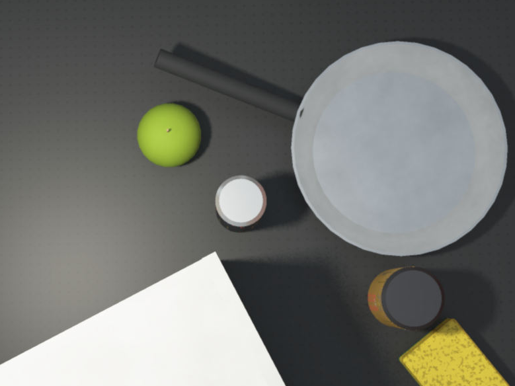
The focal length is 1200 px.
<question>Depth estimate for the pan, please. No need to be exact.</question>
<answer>about 138 centimetres</answer>
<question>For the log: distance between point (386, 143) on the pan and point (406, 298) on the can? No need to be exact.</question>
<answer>about 21 centimetres</answer>
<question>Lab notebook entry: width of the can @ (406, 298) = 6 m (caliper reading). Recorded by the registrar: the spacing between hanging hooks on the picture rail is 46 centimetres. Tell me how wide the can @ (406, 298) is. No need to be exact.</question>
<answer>About 6 centimetres, going by the photo. Is 6 m a typo?</answer>
